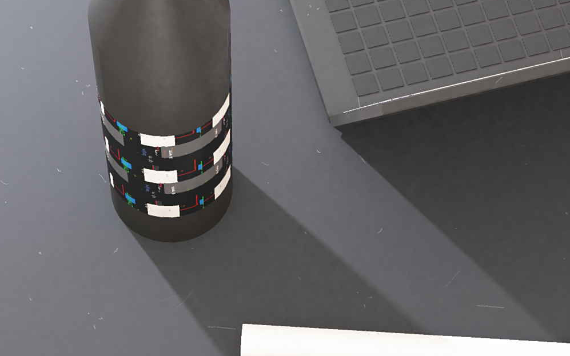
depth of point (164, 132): 1.237 meters.
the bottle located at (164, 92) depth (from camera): 1.194 meters.
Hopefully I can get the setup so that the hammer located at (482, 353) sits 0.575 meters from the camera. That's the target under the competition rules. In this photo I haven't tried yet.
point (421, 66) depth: 1.436 meters.
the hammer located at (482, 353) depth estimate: 1.316 meters.
